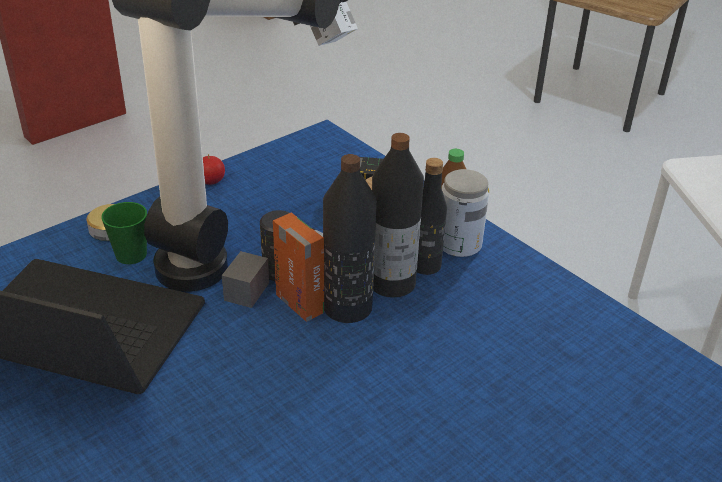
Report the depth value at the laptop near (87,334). Approximately 1.26 m.
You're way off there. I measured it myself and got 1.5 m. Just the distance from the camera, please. 1.5 m.
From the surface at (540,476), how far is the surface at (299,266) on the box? Approximately 0.61 m.
